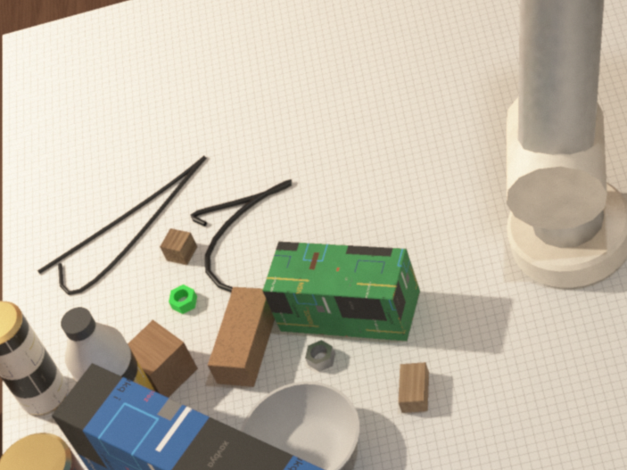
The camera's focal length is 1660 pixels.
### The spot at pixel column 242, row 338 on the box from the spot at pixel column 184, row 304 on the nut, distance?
0.1 meters

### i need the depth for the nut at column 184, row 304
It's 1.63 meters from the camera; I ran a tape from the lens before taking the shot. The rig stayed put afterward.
1.63 meters

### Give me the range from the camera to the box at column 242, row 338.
1.56 meters

